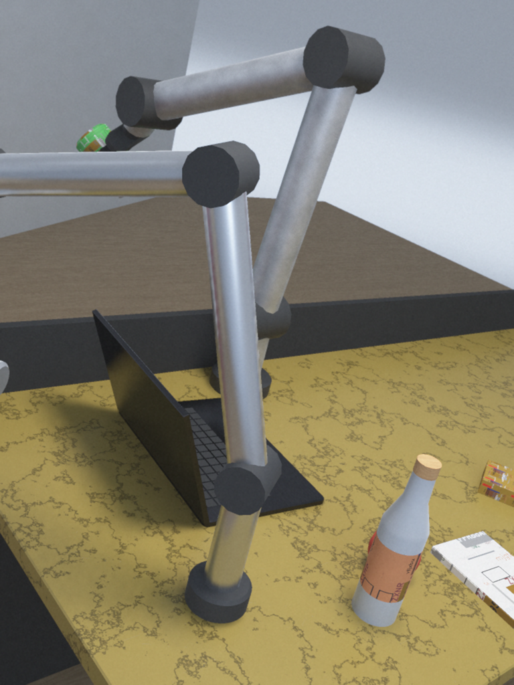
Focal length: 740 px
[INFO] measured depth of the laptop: 99 centimeters
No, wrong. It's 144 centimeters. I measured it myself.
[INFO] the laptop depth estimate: 144 centimeters
